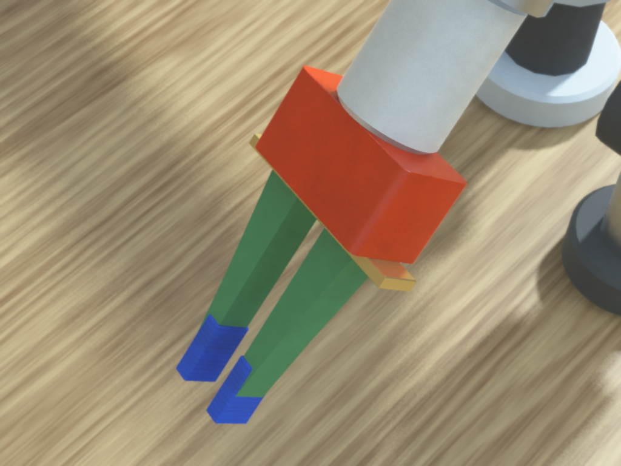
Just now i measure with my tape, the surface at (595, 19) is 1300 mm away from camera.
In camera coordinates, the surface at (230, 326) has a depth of 759 mm.
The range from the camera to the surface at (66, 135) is 1308 mm.
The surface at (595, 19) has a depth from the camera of 1300 mm.
